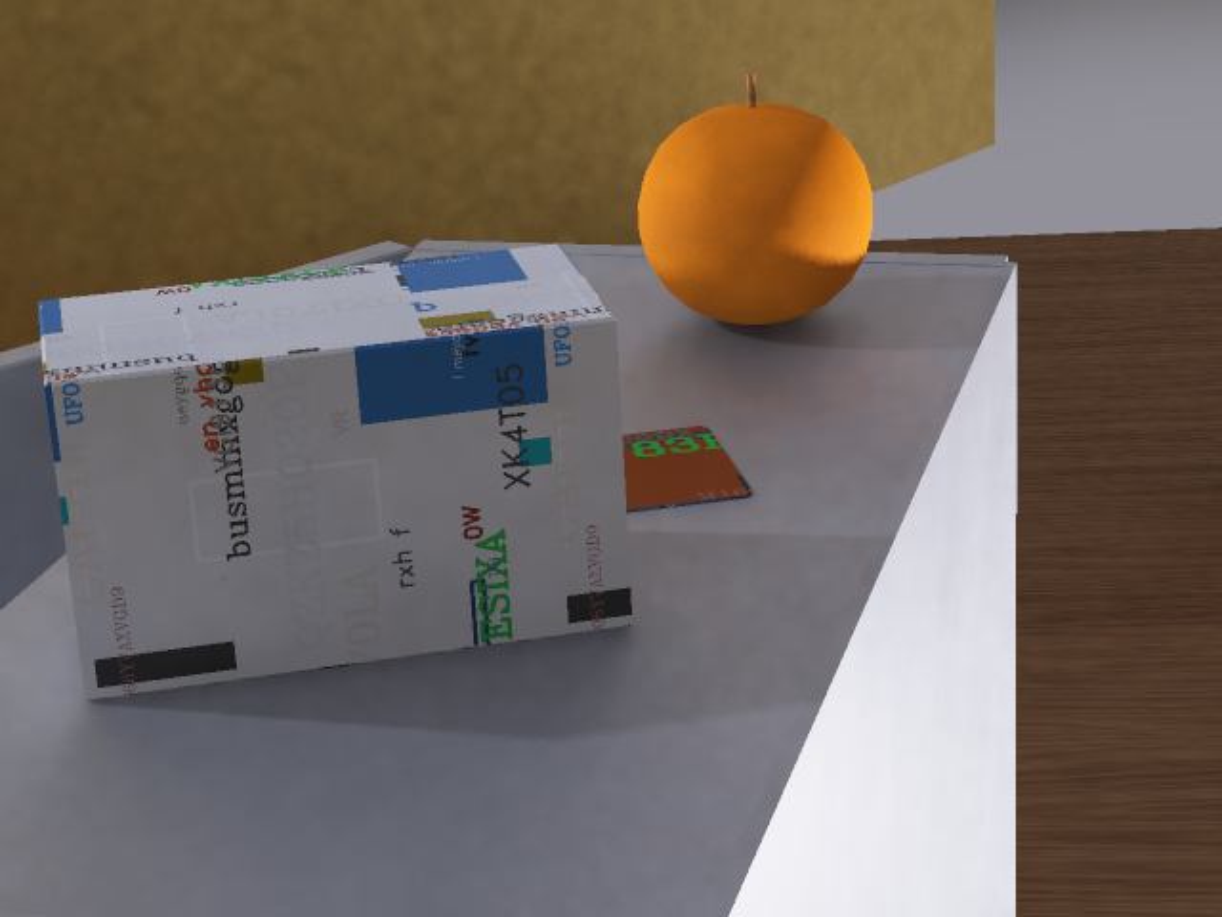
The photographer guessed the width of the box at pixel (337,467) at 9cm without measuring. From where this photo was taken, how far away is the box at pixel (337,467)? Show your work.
True span ~ 12.3 cm
Edge pixels: (59, 501), (621, 439)
Span in pixels = sqrt((621 - 59)**2 + (501 - 439)**2) = 565 px
Focal length ~ 2710 px
Distance from the camera = focal length * true span / span in pixels = 2710 * 12.3 / 565 = 59.0 cm
